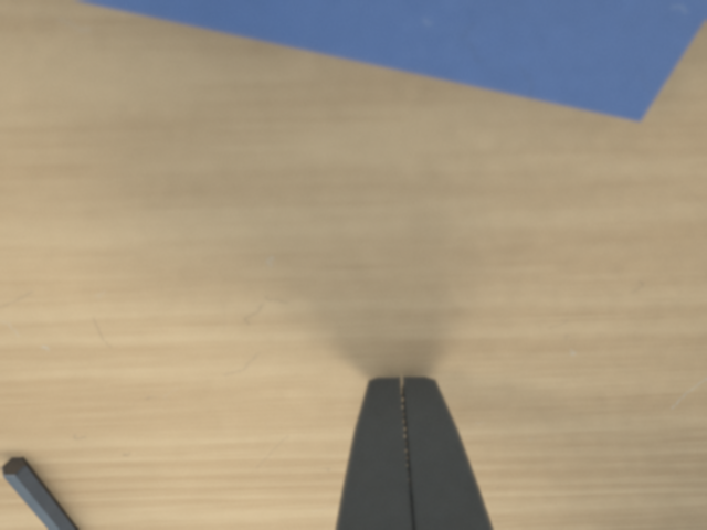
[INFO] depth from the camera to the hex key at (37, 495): 16.5 cm.
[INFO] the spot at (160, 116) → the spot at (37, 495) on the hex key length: 13 cm.
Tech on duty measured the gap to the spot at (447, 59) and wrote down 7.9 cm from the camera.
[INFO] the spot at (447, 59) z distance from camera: 7.9 cm.
